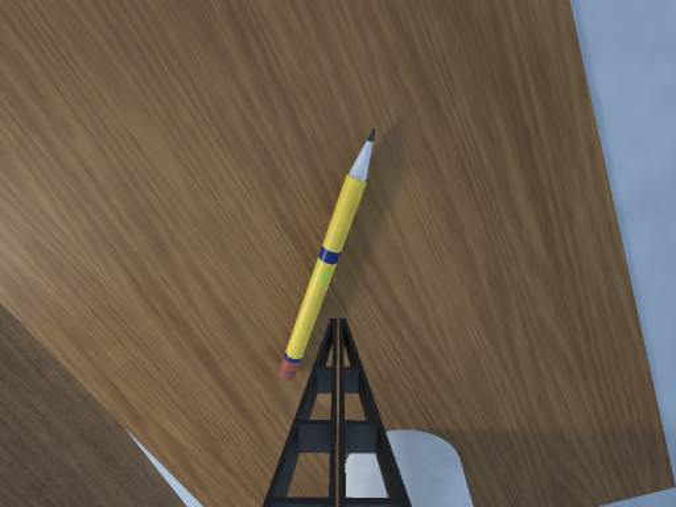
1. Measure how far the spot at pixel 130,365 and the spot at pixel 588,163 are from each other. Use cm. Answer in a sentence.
They're about 26.7 centimetres apart.
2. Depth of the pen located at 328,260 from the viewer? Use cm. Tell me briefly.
About 19.4 centimetres from the camera.
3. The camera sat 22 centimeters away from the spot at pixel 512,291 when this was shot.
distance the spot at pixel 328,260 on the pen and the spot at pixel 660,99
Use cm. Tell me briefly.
Straight line: 16.7 centimetres.
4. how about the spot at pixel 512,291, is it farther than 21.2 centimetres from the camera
yes
